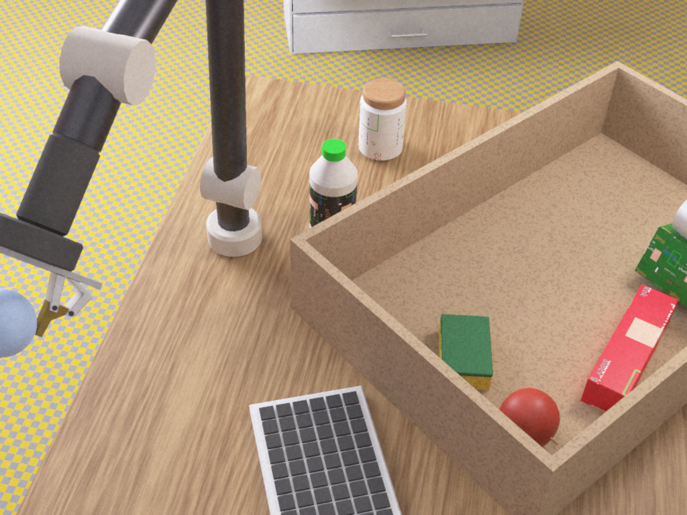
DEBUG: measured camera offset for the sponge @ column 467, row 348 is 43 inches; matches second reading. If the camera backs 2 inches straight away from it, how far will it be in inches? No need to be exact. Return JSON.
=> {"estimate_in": 45}
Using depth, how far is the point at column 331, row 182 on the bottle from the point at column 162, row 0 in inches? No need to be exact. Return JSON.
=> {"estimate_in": 16}
